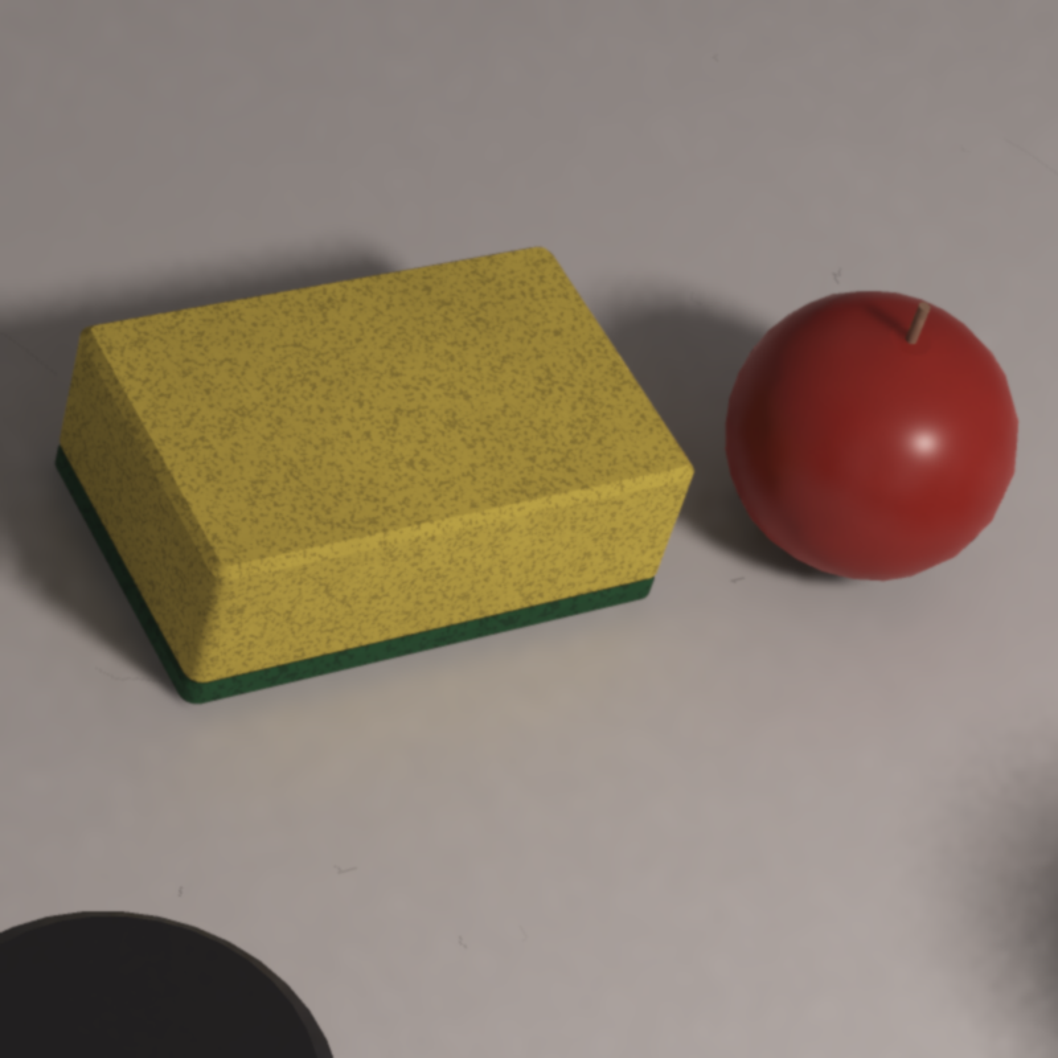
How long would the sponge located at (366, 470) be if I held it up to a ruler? 11.9 centimeters
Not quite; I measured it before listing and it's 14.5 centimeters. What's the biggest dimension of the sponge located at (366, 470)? 14.5 centimeters
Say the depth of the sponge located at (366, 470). 94.2 centimeters
